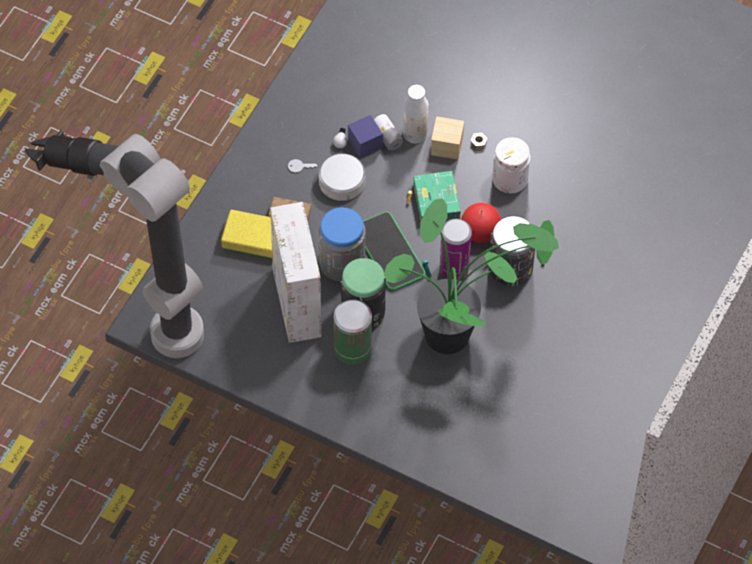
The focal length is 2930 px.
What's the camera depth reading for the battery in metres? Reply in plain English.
Measured from the camera, the battery is 5.38 m away.
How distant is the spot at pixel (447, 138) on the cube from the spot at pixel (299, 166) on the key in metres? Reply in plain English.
A straight line from the spot at pixel (299, 166) on the key to the spot at pixel (447, 138) on the cube would be 0.28 m long.
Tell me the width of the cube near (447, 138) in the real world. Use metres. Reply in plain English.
Measured across, the cube near (447, 138) comes to 0.05 m.
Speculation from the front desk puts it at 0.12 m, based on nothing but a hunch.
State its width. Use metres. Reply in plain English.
The width of the cube near (447, 138) is 0.05 m.
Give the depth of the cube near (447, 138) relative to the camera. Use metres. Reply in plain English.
Relative to the camera, the cube near (447, 138) sits at a depth of 5.35 m.
